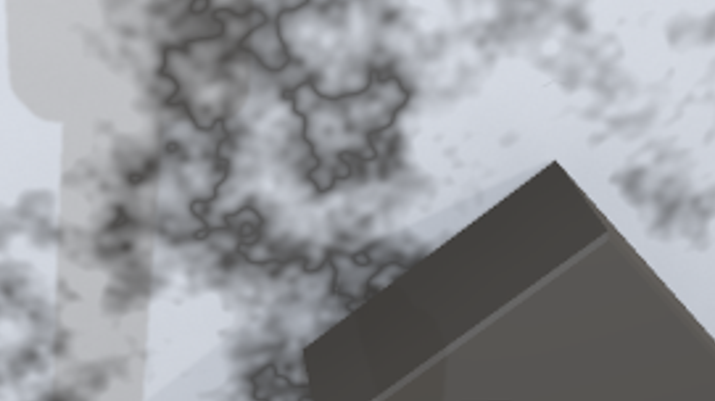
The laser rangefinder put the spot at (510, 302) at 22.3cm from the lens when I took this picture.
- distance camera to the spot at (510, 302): 22.3cm
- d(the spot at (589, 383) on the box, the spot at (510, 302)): 2.8cm
